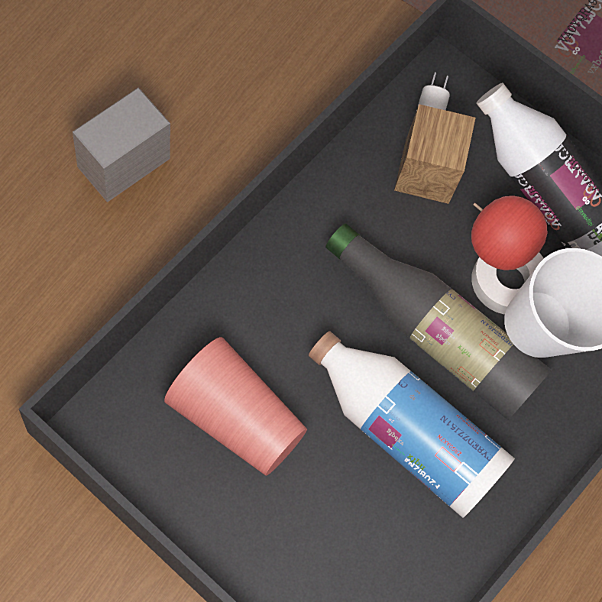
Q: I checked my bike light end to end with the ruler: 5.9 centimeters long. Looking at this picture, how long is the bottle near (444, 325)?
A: 23 centimeters.
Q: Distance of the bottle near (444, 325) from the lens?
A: 114 centimeters.
